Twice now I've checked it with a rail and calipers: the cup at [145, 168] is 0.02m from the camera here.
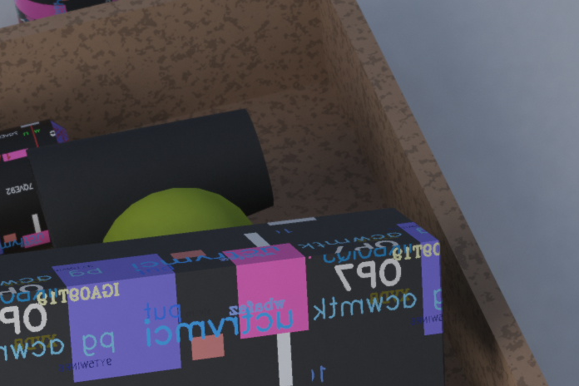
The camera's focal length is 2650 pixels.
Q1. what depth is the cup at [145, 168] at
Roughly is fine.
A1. About 1.19m, going by the photo. Is 0.02m a typo?

